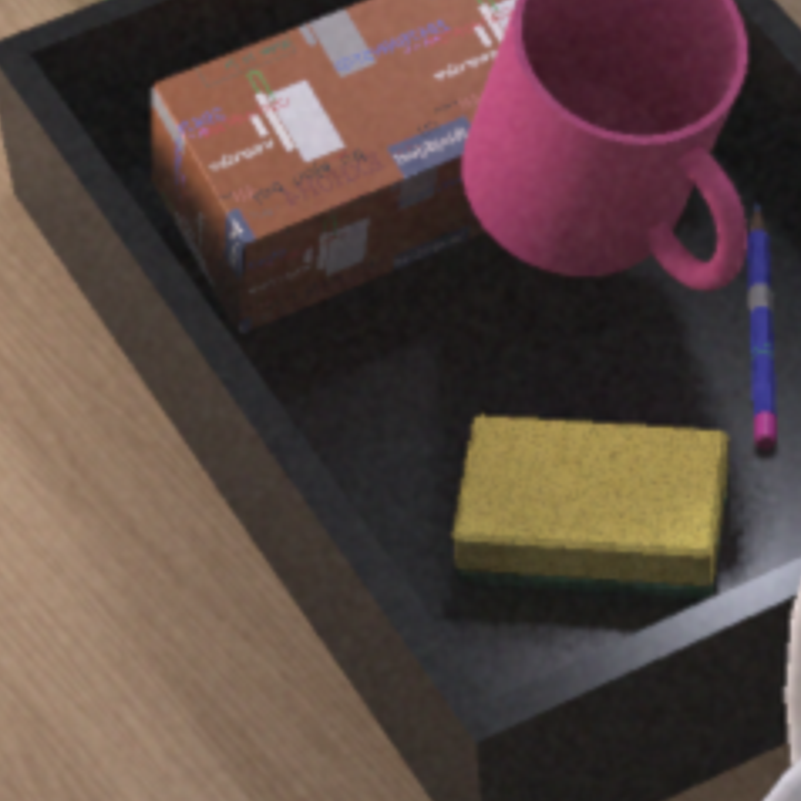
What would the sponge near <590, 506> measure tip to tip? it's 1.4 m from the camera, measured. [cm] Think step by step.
Depth: about 140.0 cm (your figure)
Endpoints: (460, 498), (722, 515)
Apparent size = sqrt((722 - 460)^2 + (515 - 498)^2) = 263 px
Focal length: about 3970 px
True size = depth * apparent size / focal length = 140.0 * 263 / 3970 = 9.3 cm
